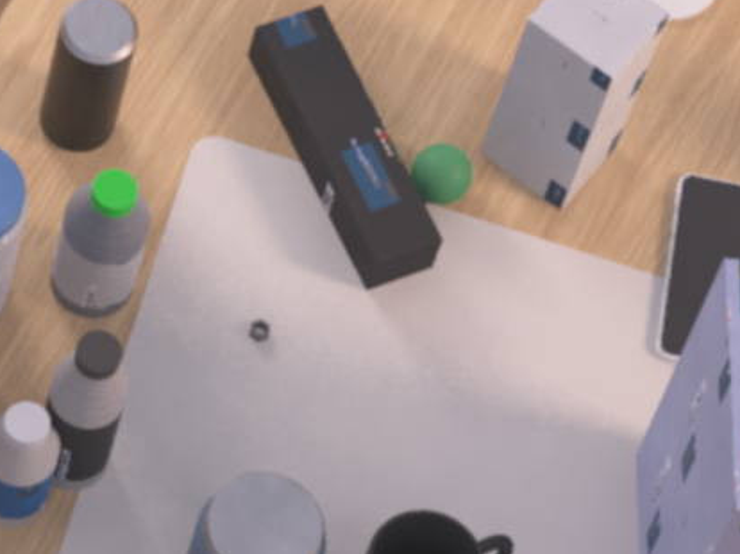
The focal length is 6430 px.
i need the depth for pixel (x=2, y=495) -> 4.2 m
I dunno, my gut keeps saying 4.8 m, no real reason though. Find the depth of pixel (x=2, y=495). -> 4.2 m
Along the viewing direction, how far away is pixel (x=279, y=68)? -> 4.4 m
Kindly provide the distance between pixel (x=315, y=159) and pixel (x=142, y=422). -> 0.2 m
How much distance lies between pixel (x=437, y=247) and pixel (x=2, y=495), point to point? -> 0.4 m
